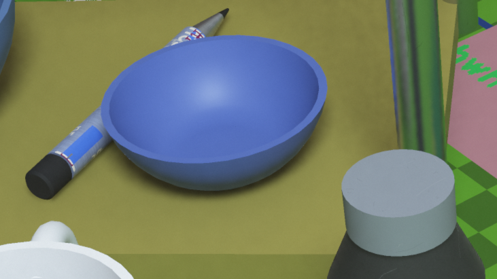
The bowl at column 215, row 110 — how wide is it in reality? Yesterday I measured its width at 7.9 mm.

Roughly 7.9 cm. The 7.9 mm figure must have the wrong number or unit.

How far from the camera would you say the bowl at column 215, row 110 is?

About 64 cm.

